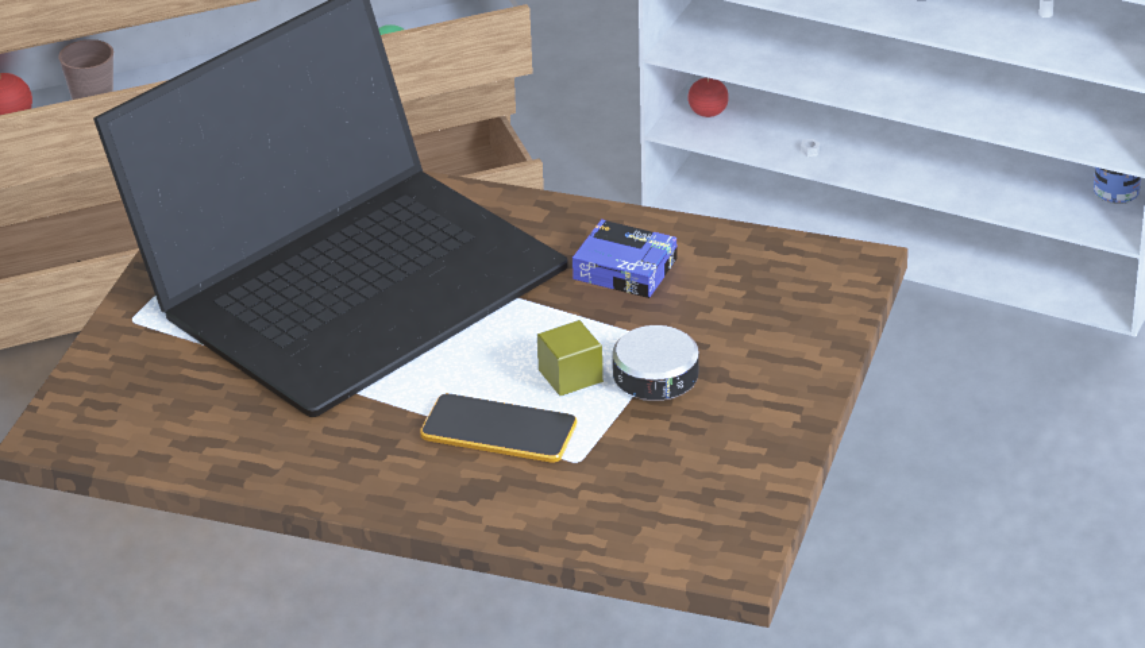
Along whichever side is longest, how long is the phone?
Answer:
14 cm
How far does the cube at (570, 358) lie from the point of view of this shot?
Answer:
303 cm
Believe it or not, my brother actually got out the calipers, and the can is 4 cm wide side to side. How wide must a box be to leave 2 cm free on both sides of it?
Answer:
8 cm
